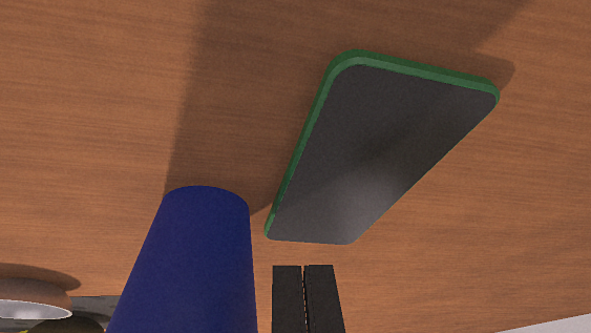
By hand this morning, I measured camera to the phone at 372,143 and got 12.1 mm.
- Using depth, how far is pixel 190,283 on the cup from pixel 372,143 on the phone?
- ~9.8 centimeters
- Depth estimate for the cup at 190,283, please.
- ~11.5 centimeters
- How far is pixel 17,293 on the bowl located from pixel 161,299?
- ~22.9 centimeters
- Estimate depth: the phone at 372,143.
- It looks closer to 12.1 centimeters, so I'd double-check that 12.1 mm.
